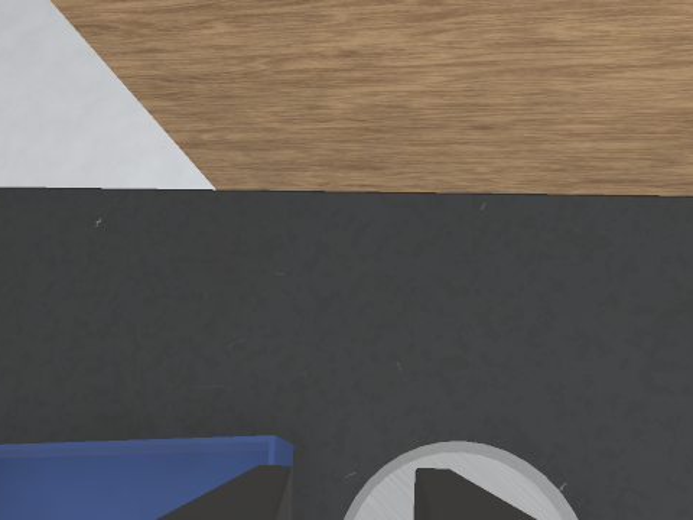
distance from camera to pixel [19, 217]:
0.456 m
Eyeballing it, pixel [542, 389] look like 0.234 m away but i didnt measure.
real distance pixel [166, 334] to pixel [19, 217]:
0.132 m
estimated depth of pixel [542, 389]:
0.337 m
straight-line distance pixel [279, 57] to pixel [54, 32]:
1.193 m
